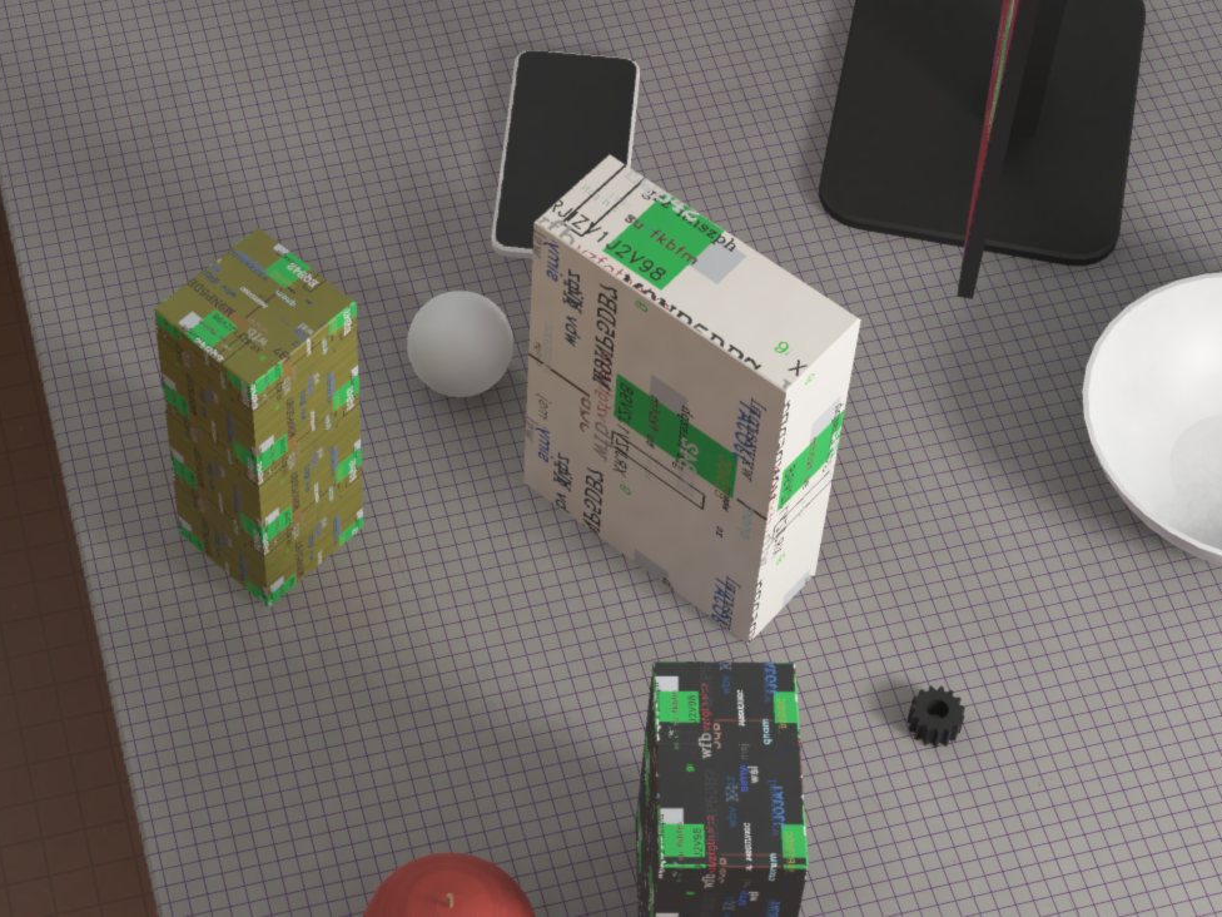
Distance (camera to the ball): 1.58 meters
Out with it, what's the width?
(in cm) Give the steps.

Depth ≈ 158.0 cm (your figure)
Edges: (407, 343), (512, 343)
Span in the image = 512 − 407 = 105 px
Focal length ≈ 3140 px
True span = depth × span in the image ÷ focal length = 158.0 × 105 ÷ 3140 = 5.3 cm
